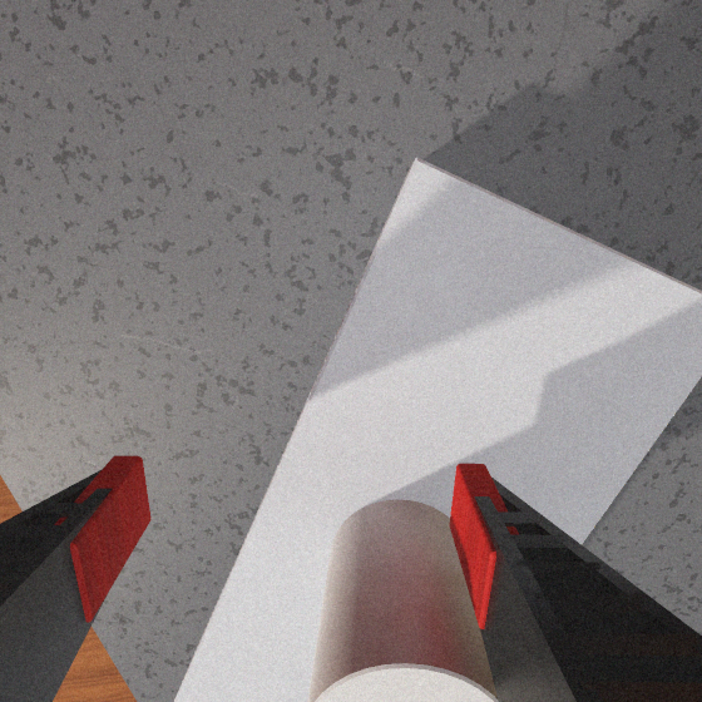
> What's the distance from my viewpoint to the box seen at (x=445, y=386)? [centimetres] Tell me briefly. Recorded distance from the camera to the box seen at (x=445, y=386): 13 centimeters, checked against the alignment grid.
13 centimeters from the camera.
